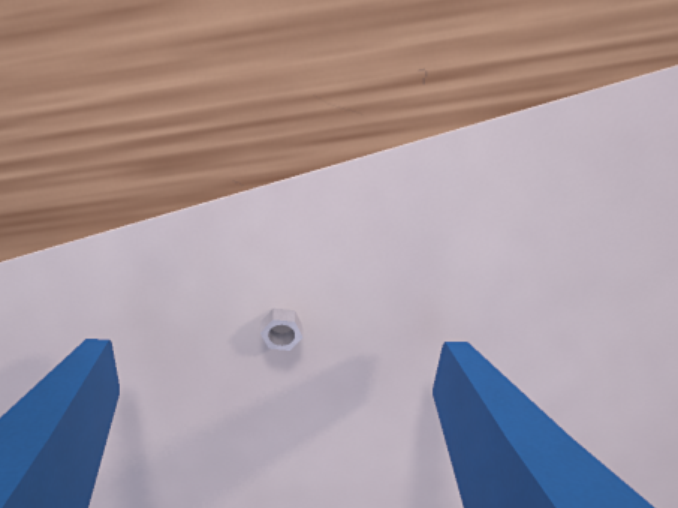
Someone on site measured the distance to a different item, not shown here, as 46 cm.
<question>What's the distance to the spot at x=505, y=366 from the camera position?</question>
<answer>About 15 cm</answer>
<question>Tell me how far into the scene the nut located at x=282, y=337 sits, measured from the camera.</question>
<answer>About 13.6 cm</answer>
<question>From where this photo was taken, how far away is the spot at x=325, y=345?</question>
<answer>About 14.1 cm</answer>
